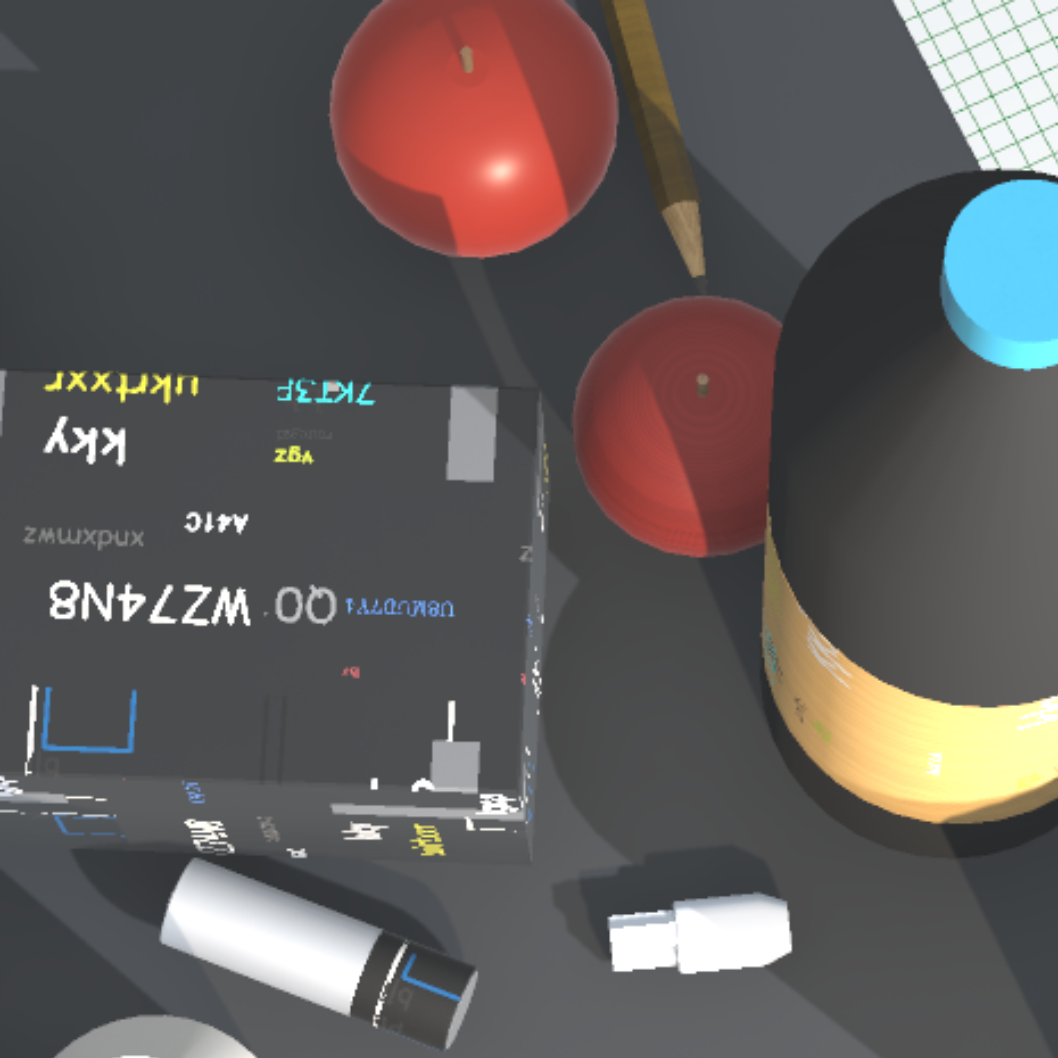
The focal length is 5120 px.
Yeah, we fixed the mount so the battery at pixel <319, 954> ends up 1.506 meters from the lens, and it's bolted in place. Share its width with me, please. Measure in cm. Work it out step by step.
Depth = 150.6 cm (as stated)
Opposite edges: (302, 995), (334, 912)
Size in the image = √((334 − 302)² + (995 − 912)²) = 89 px
Real size = depth × size in the image ÷ focal length = 150.6 × 89 ÷ 5120 = 2.6 cm
